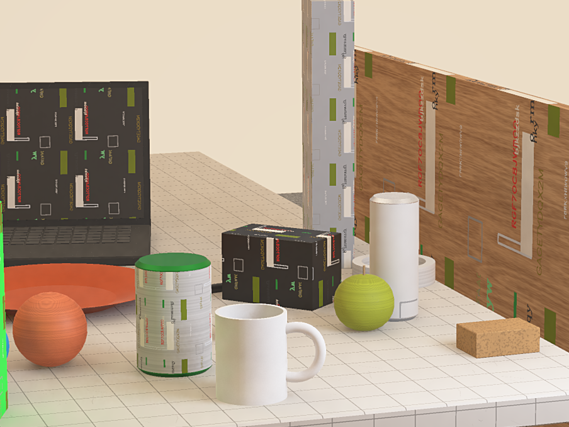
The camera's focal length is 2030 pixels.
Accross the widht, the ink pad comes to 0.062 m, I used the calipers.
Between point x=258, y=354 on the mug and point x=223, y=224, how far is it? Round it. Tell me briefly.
That's roughly 0.9 m.
